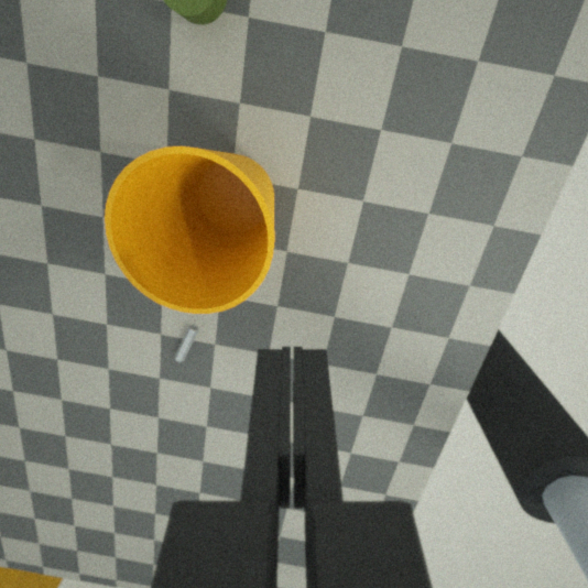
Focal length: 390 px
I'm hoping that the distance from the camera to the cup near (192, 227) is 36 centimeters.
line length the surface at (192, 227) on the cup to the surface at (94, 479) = 33.6 centimeters.
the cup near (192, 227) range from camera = 27.1 centimeters.
